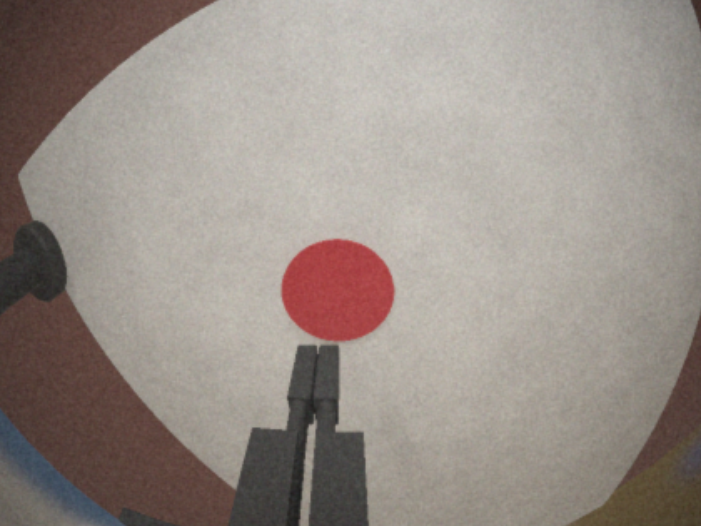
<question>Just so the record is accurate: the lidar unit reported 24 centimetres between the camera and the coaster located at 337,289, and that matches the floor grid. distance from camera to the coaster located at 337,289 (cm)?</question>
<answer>24 centimetres</answer>
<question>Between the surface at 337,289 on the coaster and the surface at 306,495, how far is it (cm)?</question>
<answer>approximately 36.5 centimetres</answer>
